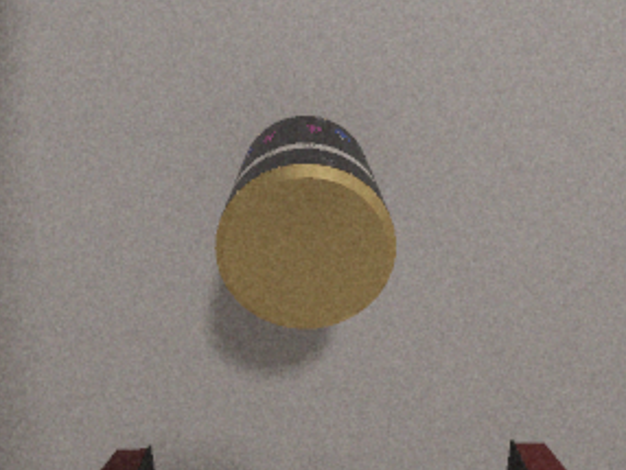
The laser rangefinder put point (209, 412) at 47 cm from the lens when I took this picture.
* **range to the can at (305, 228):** 25.7 cm.
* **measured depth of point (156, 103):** 36.6 cm.
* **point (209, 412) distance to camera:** 47 cm.
